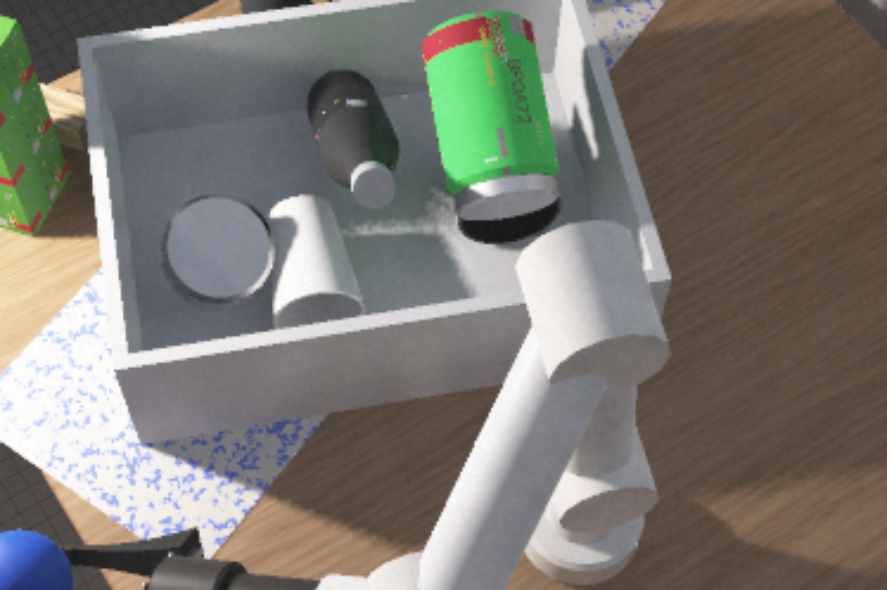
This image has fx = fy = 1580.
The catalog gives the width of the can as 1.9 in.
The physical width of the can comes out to 1.9 in.
